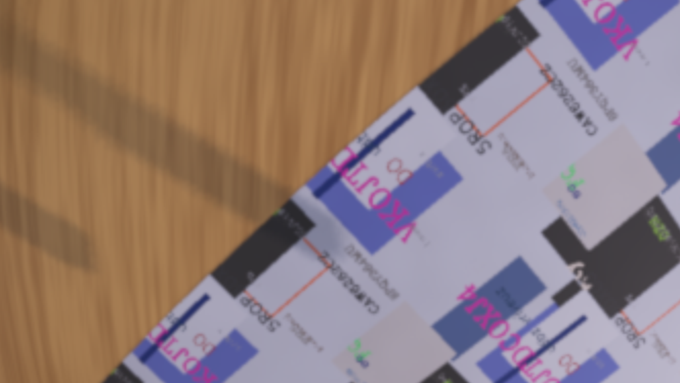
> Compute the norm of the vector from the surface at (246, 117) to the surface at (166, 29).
32 millimeters
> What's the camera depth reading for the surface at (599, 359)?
166 millimeters
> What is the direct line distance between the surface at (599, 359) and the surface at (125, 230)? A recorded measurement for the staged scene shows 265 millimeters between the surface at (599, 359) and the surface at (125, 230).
265 millimeters
